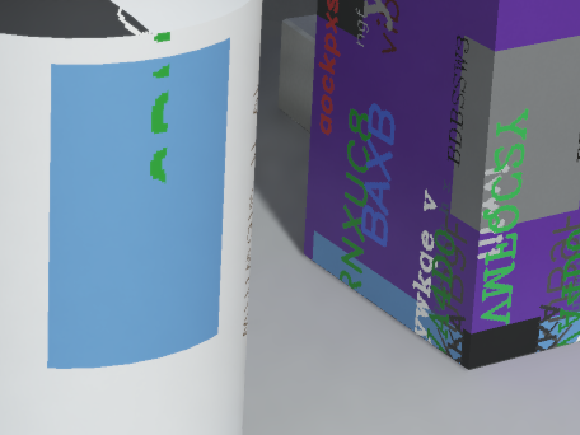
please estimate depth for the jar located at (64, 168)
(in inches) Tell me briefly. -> It's roughly 16.9 inches from the lens.
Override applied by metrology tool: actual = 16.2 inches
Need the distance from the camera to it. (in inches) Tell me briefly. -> Depth: 16.2 inches.
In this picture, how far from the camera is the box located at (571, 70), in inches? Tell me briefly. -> It's 19.5 inches away.
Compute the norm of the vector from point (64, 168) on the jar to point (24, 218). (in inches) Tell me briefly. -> 0.4 inches
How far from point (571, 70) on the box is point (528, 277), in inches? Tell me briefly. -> I get 1.6 inches.
